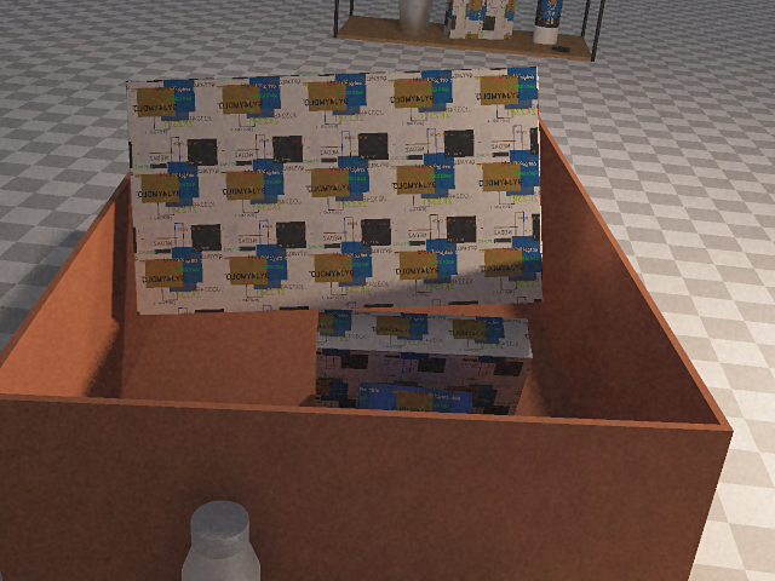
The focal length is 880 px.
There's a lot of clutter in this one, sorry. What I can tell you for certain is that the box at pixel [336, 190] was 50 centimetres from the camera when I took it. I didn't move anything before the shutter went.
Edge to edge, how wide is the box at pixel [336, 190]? About 13.3 centimetres.
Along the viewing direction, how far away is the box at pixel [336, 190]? 50 centimetres.
